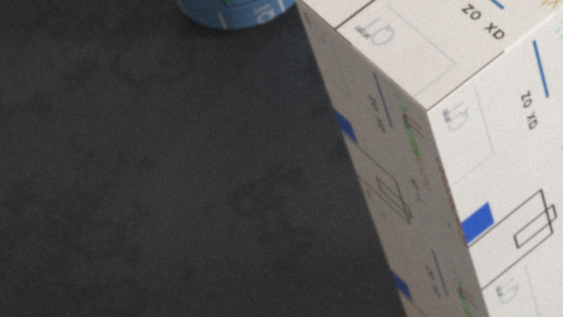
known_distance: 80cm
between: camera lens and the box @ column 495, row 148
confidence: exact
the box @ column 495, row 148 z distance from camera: 80cm
